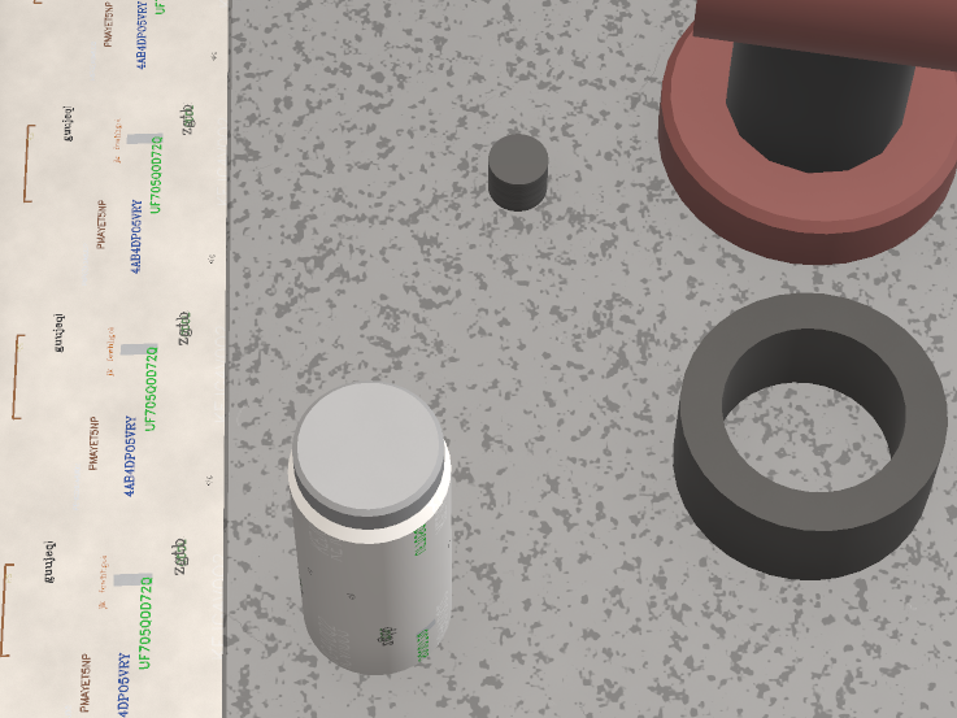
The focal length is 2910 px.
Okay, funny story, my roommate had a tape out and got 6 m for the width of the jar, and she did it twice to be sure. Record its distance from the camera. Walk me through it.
6 m can't be right, so I'll go by the picture.
True span: about 5.9 cm
Edge pixels: (294, 527), (451, 527)
Apparent span = 451 - 294 = 157 px
Depth = focal length * true span / apparent span = 2910 * 5.9 / 157 = 109.4 cm
